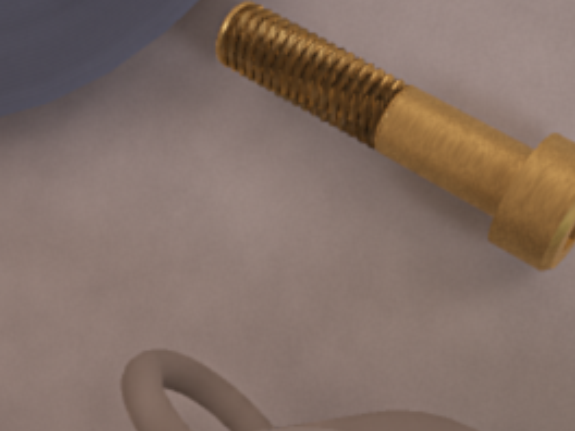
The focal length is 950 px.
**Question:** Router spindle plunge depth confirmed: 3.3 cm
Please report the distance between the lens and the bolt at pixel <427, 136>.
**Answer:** Approximately 24.3 cm

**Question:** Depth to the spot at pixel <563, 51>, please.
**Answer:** Approximately 26 cm

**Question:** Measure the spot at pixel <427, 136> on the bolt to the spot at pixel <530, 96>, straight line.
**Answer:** Approximately 3.6 cm

